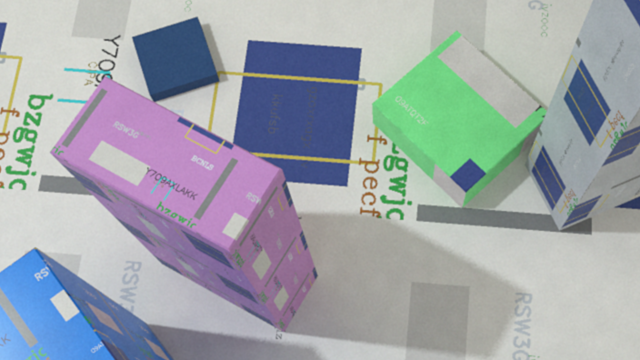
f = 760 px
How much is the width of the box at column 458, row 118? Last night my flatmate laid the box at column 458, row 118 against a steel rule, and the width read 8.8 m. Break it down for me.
8.8 m can't be right, so I'll go by the picture.
Depth ≈ 49.0 cm
Opposite edges: (410, 70), (509, 164)
Span in the image = √((509 - 410)² + (164 - 70)²) = 137 px
Real span = depth · span in the image / focal length = 49.0 · 137 / 760 = 8.8 cm
